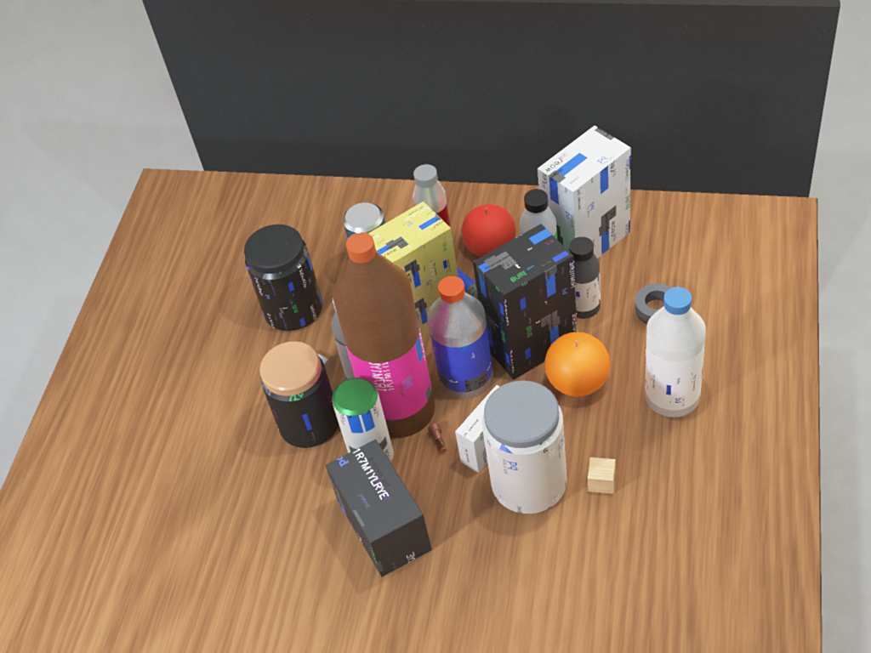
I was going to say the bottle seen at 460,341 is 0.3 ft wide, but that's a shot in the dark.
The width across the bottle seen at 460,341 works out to 0.2 ft.
